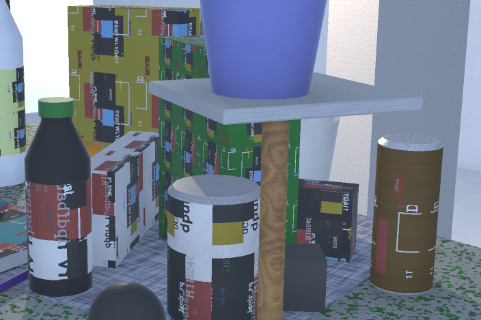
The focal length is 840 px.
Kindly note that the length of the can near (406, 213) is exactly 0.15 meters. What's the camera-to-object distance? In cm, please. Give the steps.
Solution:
True span ≈ 15.0 cm (your figure)
Opposite edges: (398, 296), (411, 133)
Span in pixels = √((411 - 398)² + (296 - 133)²) = 164 px
Depth = focal length × true span / span in pixels = 840 × 15.0 / 164 = 76.8 cm
